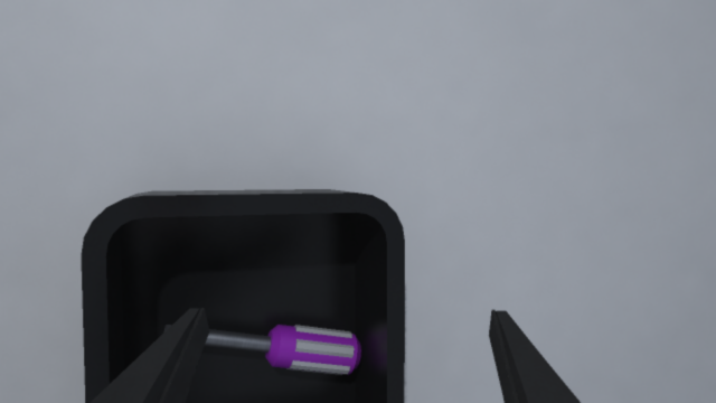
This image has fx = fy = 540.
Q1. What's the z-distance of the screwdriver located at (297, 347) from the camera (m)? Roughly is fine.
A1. ~0.23 m

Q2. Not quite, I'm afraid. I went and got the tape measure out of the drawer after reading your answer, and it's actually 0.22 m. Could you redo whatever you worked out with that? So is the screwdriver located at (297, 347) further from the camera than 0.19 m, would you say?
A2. yes

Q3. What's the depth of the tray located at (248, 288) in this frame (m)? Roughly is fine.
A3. ~0.23 m

